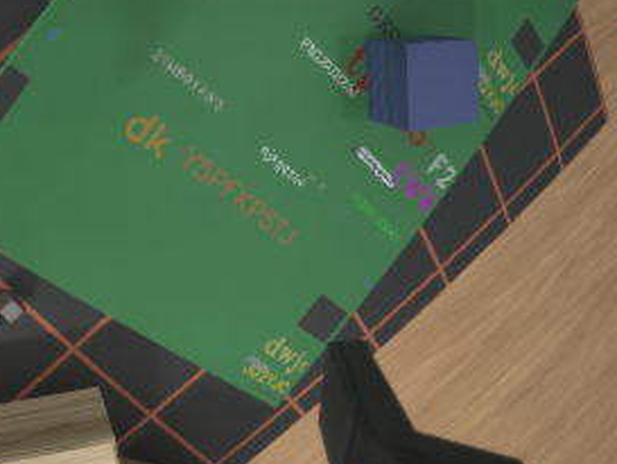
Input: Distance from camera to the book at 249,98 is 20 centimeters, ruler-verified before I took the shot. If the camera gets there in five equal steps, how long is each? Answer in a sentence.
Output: That comes to 4 centimeters.
